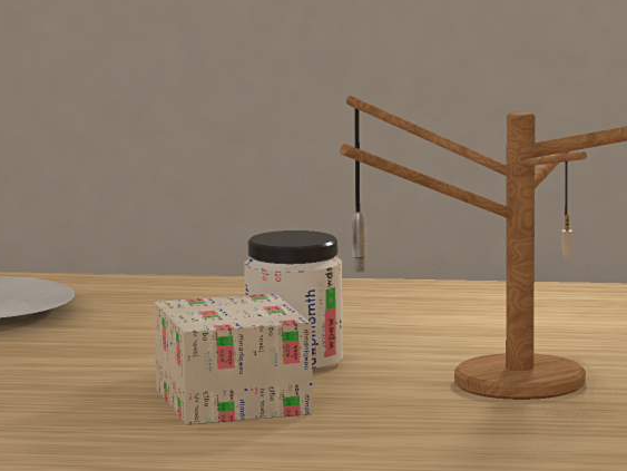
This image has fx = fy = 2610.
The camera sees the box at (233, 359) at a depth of 2.04 meters.
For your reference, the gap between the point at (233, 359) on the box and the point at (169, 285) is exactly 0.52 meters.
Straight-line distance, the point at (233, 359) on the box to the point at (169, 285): 0.52 meters.
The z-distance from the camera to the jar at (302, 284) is 2.17 meters.
